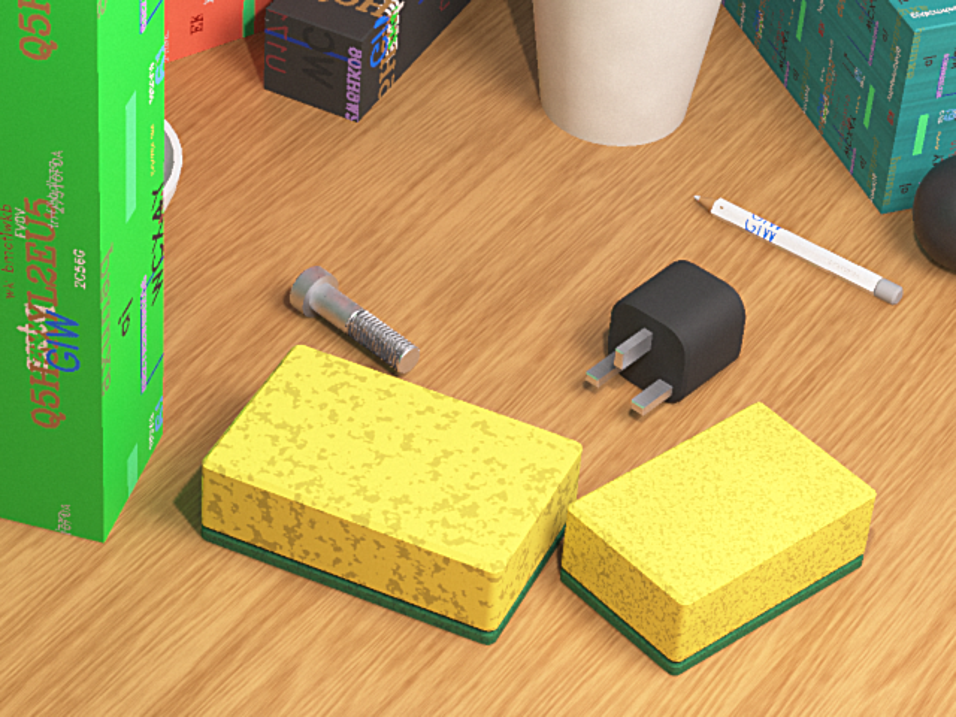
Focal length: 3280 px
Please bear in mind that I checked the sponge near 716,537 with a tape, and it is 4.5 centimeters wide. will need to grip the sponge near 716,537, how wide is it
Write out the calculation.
Real size ≈ 4.5 cm, as given
No estimate is needed, so the answer is 4.5 cm.
